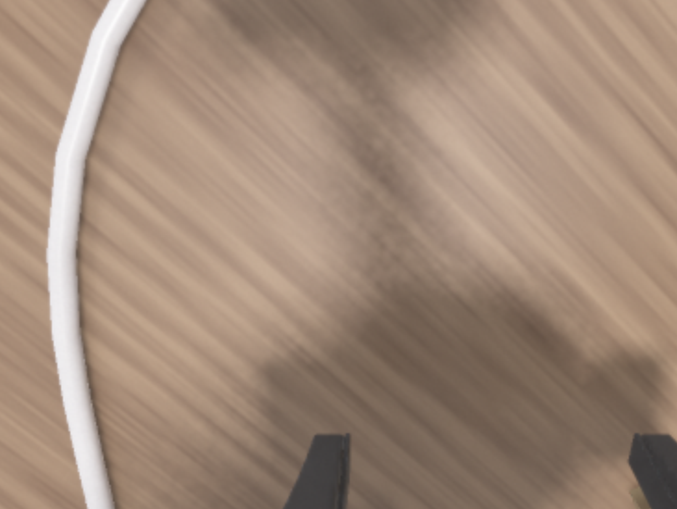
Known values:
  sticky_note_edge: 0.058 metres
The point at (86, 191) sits 0.12 metres from the camera.
